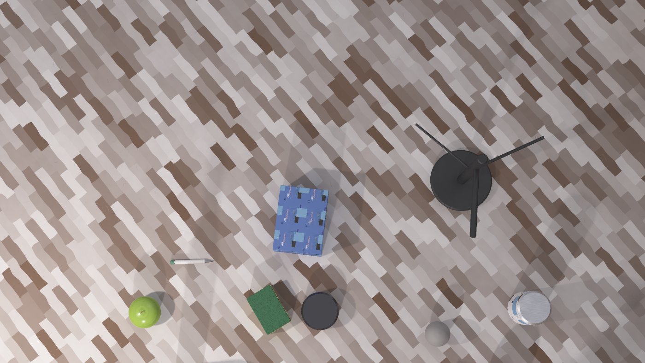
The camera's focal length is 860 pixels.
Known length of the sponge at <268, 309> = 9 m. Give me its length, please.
I think there's been a mix-up: it looks like 9 cm, not 9 m.
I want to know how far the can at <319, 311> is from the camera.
193 cm
